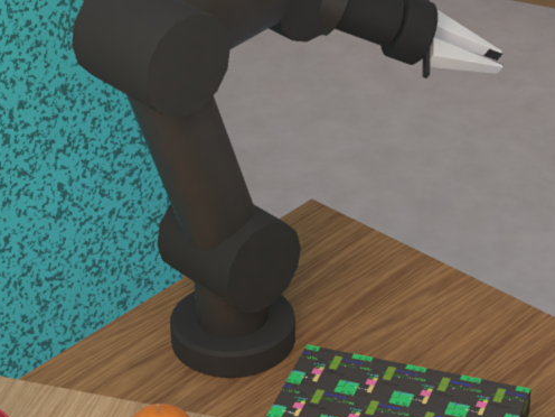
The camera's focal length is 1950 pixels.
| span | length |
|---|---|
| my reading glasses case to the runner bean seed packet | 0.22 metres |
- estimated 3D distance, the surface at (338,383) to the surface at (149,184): 0.68 metres.
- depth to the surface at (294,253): 2.01 metres.
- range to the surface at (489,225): 3.44 metres.
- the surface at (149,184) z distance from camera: 2.48 metres.
